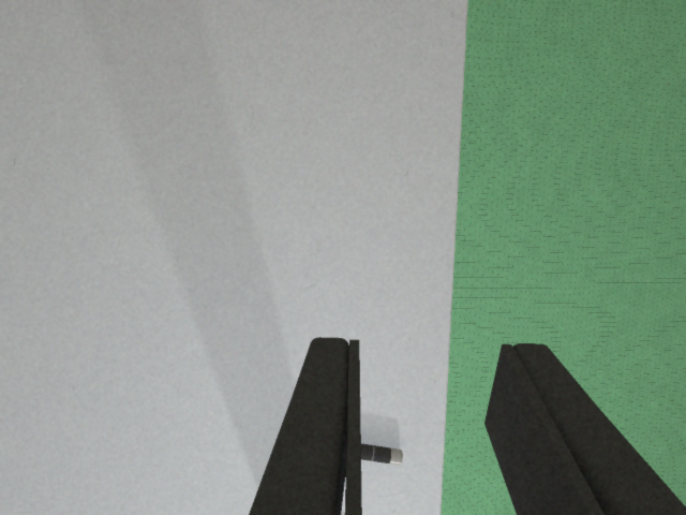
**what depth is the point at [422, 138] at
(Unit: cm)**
Approximately 38 cm.

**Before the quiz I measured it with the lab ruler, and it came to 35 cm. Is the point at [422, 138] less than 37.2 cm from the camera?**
Yes

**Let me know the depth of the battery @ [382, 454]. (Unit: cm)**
That's 37 cm.

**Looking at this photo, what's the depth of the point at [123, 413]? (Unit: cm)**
The depth is 35.7 cm.

